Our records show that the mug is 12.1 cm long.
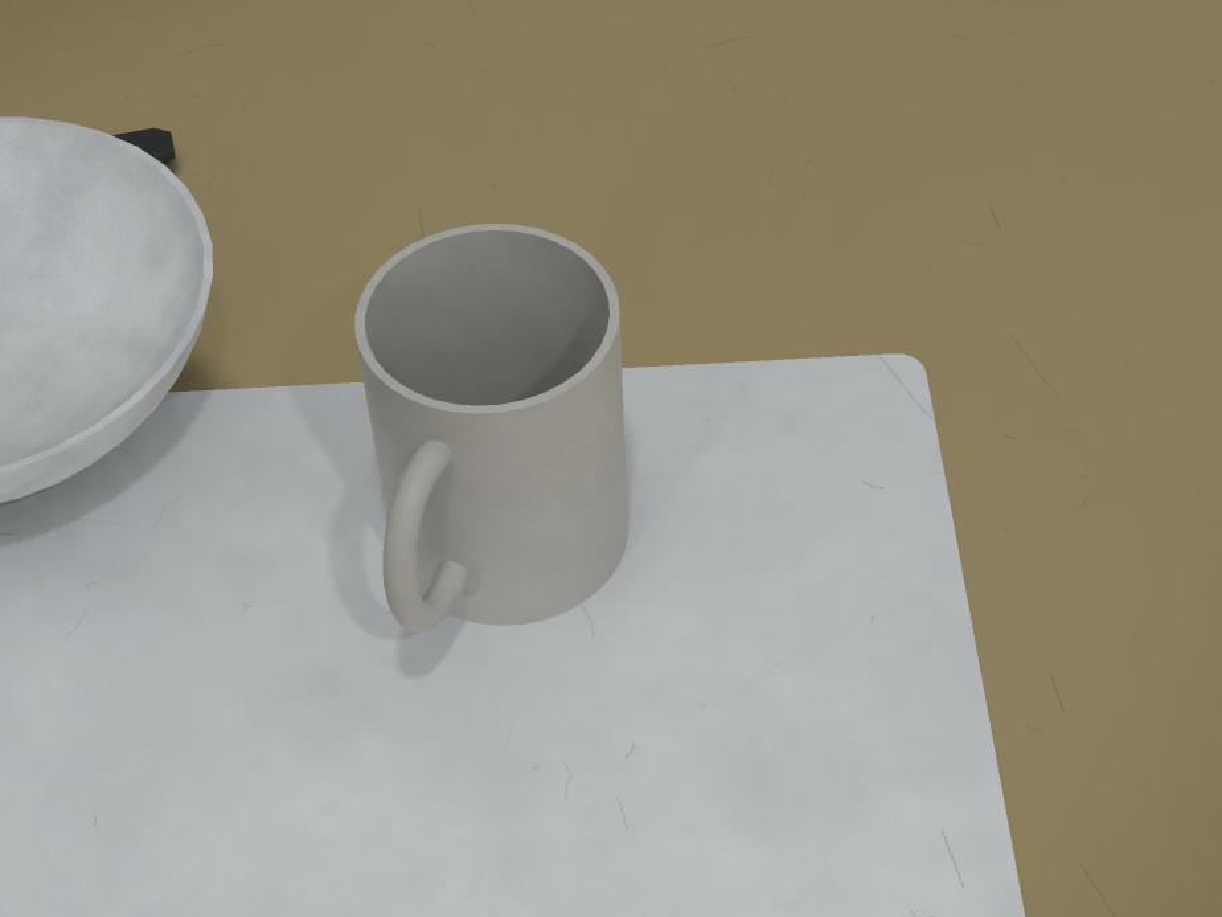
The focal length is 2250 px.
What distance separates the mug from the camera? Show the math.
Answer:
Actual size = 12.1 cm (your figure)
Endpoints: (479, 225), (511, 624)
Apparent size = sqrt((511 - 479)^2 + (624 - 225)^2) = 400 px
Distance from the camera = focal length * actual size / apparent size = 2250 * 12.1 / 400 = 68.1 cm
